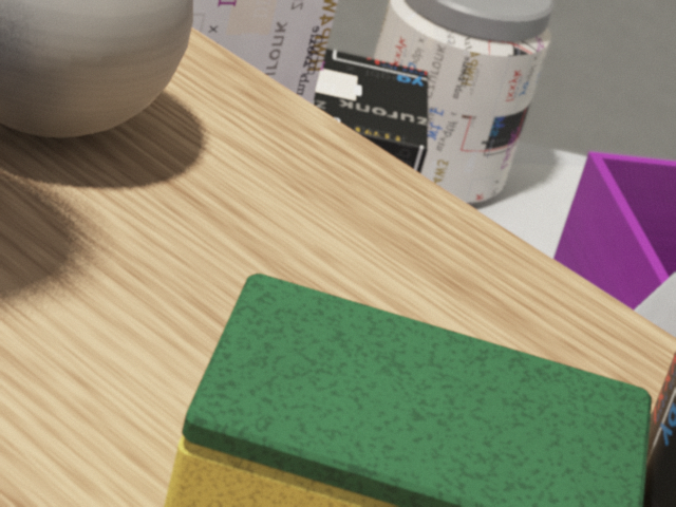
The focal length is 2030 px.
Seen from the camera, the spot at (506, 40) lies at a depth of 103.4 centimeters.
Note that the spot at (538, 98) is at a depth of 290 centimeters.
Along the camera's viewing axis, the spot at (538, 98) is 290 centimeters out.
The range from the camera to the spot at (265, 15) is 77.6 centimeters.
